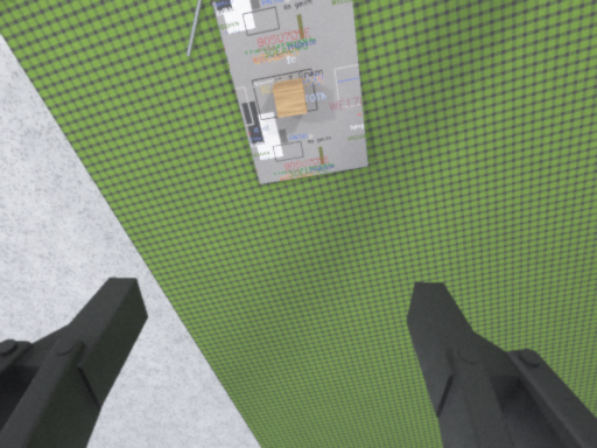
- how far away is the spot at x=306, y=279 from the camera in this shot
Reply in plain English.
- The spot at x=306, y=279 is at a depth of 54.9cm.
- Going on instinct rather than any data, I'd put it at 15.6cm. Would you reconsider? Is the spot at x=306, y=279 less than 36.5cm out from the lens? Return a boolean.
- False
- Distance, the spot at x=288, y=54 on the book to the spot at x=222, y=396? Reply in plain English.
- The spot at x=288, y=54 on the book and the spot at x=222, y=396 are 192.8cm apart.
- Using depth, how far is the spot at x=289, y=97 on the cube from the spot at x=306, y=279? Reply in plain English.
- Between the spot at x=289, y=97 on the cube and the spot at x=306, y=279, the distance is 27.8cm.
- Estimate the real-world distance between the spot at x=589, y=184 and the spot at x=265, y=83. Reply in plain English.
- A straight line from the spot at x=589, y=184 to the spot at x=265, y=83 would be 42.6cm long.
